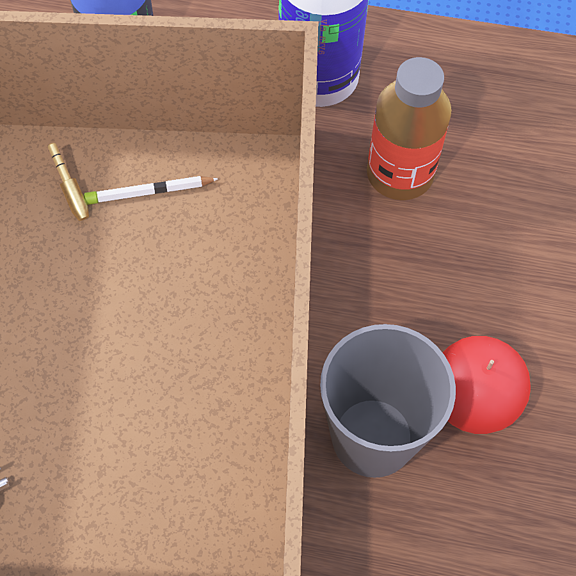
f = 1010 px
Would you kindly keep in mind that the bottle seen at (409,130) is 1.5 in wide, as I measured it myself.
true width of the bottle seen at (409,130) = 1.5 in
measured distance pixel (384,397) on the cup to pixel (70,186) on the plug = 8.3 in
